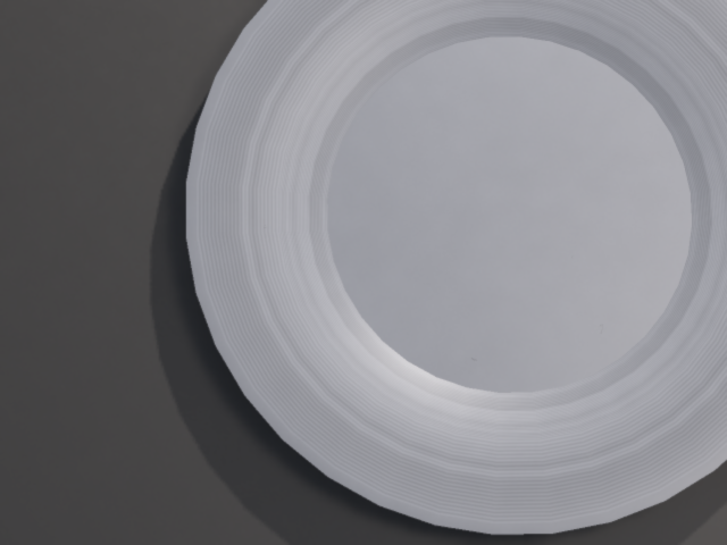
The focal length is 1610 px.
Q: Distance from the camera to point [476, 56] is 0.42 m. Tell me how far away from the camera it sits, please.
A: It's 0.42 m away.
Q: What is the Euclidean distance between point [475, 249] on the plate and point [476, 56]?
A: It comes to 0.051 m.
